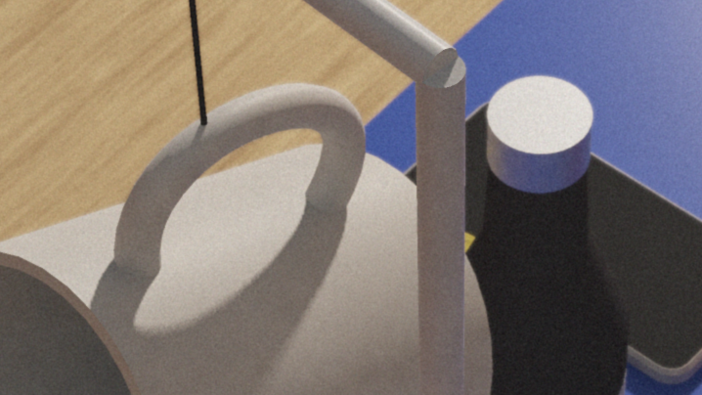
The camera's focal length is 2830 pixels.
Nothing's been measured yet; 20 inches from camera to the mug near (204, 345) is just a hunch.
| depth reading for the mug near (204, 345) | 23.4 inches |
